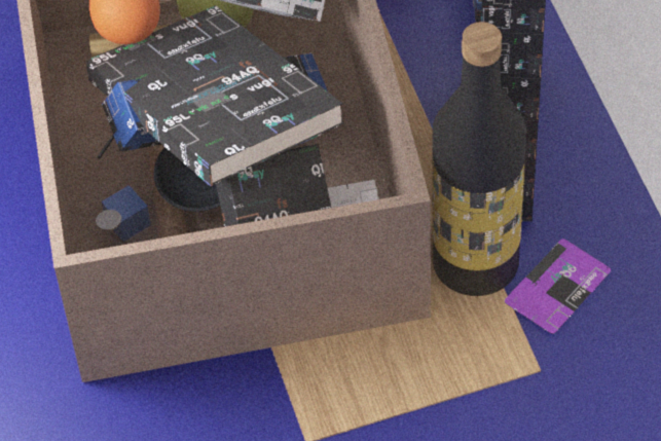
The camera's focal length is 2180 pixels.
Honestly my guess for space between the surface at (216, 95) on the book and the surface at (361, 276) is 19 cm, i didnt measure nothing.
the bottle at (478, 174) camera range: 174 cm
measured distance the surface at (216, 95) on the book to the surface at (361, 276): 20 cm
